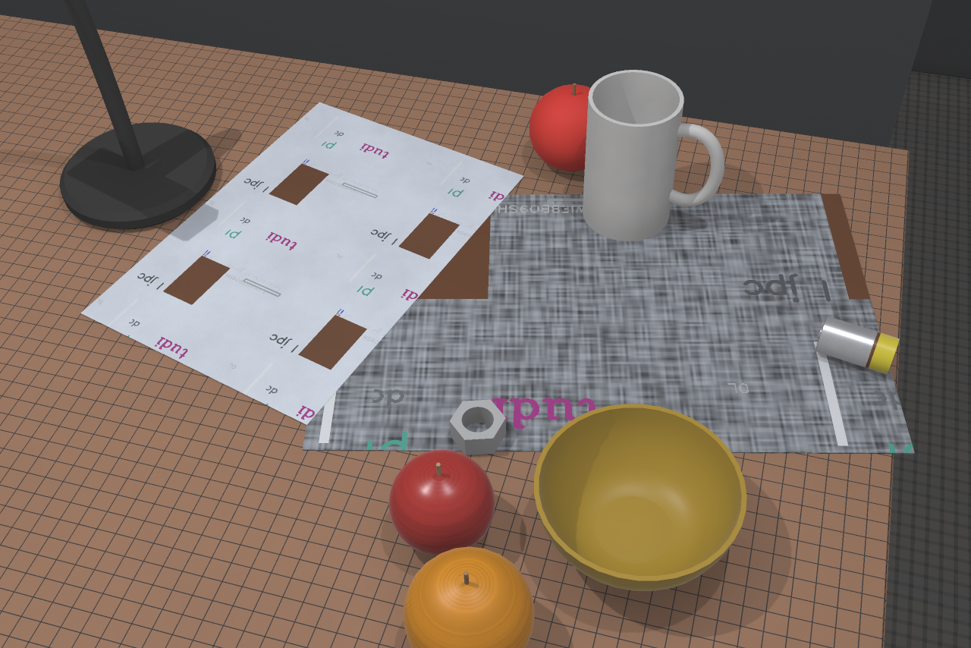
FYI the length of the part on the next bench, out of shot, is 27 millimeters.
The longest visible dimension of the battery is 51 millimeters.
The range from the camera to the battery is 759 millimeters.
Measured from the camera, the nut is 744 millimeters away.
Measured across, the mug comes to 101 millimeters.
